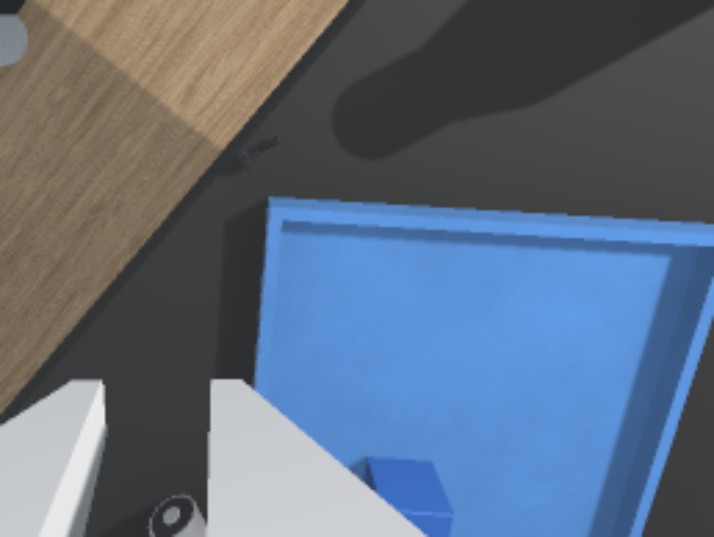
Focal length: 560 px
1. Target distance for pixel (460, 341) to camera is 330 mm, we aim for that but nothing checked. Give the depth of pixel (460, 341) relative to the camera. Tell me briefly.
It's about 294 mm away.
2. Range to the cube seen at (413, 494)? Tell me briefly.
Roughly 299 mm.
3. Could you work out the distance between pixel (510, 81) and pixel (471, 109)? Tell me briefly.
They're about 19 mm apart.
